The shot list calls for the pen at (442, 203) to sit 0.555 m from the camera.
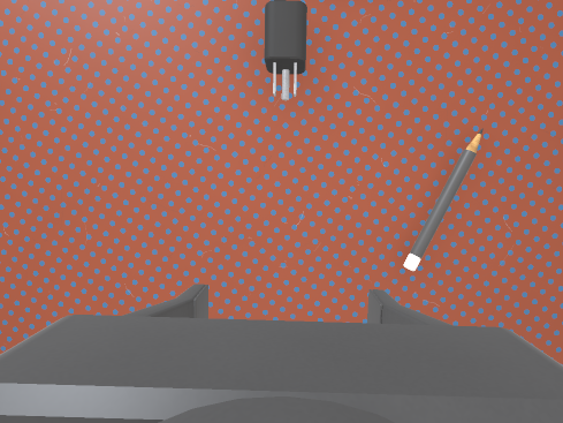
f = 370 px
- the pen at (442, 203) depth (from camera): 0.243 m
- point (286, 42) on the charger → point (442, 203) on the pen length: 0.143 m
